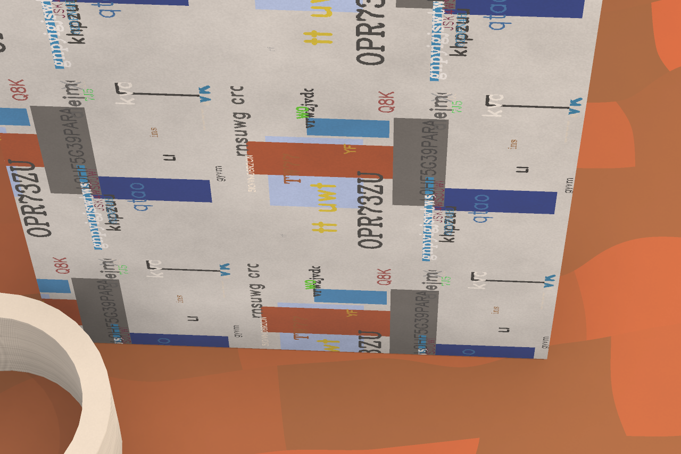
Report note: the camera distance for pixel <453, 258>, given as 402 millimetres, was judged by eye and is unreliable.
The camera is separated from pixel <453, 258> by 863 millimetres.
